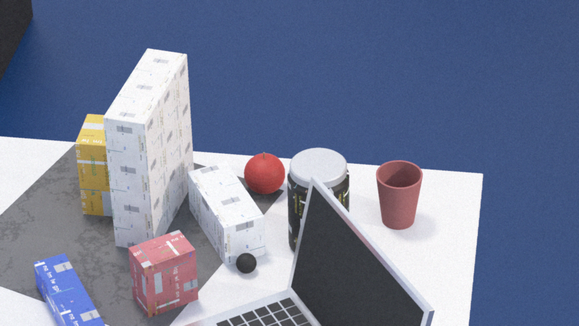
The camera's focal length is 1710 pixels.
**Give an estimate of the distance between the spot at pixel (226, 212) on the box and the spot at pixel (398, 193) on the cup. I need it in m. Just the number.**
0.24

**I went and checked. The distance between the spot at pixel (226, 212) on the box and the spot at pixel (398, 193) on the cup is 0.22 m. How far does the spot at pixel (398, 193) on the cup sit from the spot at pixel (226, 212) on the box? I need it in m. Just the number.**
0.22

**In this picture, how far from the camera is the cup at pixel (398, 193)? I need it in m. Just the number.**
2.17

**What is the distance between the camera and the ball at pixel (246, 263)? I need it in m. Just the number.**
2.13

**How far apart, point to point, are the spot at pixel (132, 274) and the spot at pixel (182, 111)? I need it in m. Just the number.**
0.24

